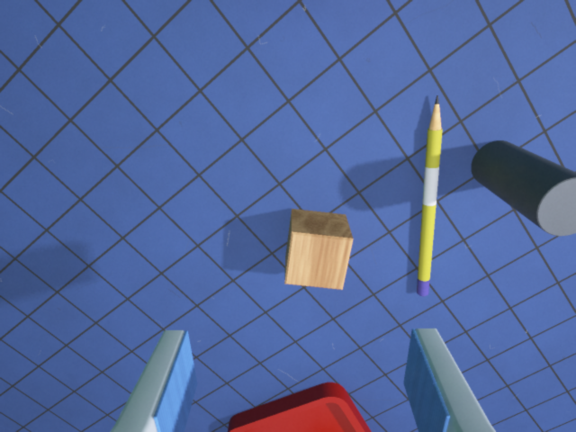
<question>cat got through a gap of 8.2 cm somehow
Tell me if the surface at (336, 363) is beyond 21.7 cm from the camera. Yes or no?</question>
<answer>Yes</answer>
